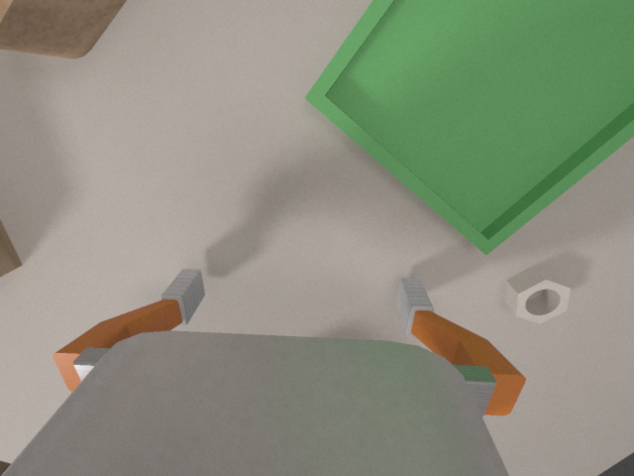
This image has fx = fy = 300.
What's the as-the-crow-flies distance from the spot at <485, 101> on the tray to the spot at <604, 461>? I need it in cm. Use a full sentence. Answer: A straight line from the spot at <485, 101> on the tray to the spot at <604, 461> would be 22 centimetres long.
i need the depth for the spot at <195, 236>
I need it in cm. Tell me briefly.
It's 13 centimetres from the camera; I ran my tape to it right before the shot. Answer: The camera depth at the spot at <195, 236> is 13 centimetres.
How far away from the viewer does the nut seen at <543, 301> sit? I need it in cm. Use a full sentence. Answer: Measured from the camera, the nut seen at <543, 301> is 13 centimetres away.
